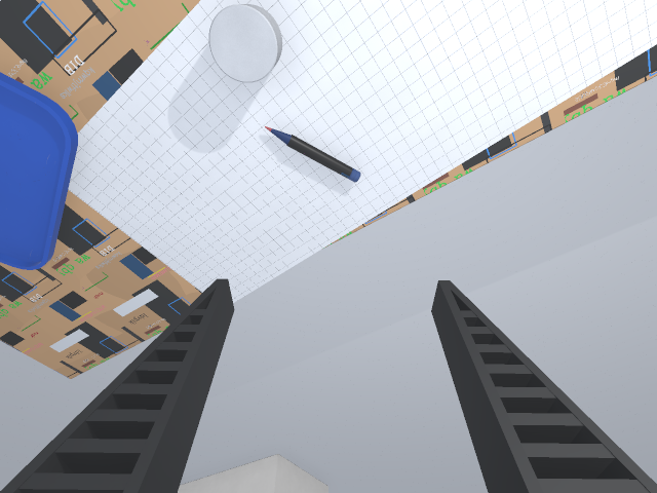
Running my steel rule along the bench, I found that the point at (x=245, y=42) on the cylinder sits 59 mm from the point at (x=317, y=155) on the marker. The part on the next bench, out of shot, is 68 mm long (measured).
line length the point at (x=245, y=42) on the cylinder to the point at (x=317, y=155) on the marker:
59 mm.
